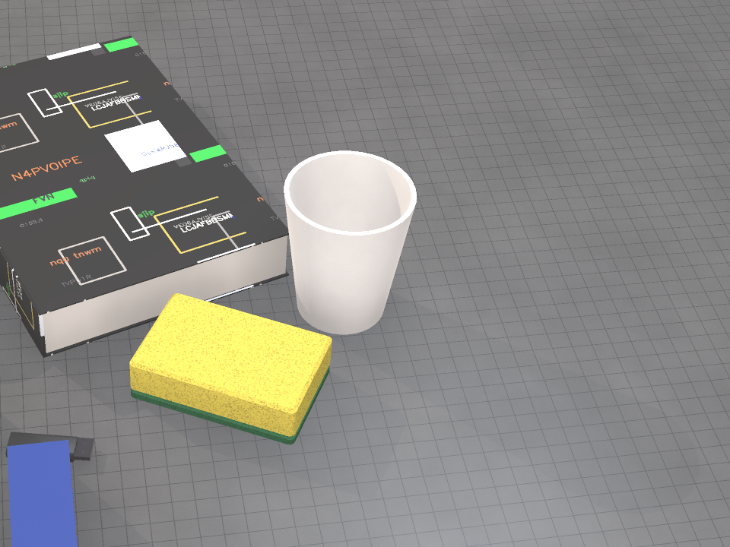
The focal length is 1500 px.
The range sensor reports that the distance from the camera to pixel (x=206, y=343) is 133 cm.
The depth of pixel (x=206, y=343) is 133 cm.
